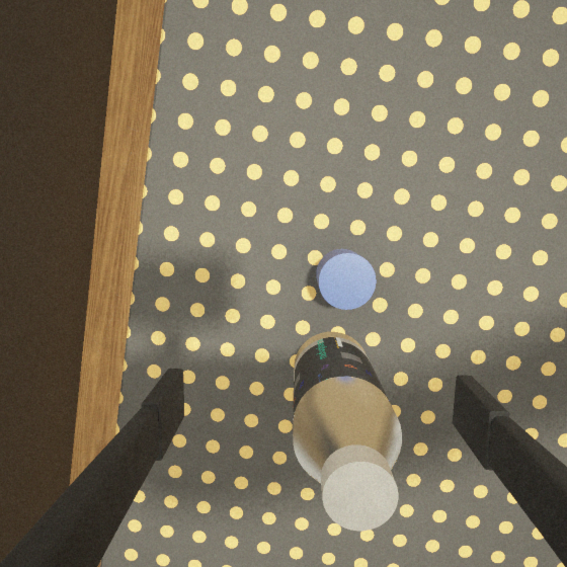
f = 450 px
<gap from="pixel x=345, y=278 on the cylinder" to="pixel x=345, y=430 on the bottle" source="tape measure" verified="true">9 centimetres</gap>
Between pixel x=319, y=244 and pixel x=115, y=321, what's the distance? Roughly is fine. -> Around 77 centimetres
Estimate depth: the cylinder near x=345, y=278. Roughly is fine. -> Around 24 centimetres
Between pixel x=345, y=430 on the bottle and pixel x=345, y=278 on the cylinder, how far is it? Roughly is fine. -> 9 centimetres
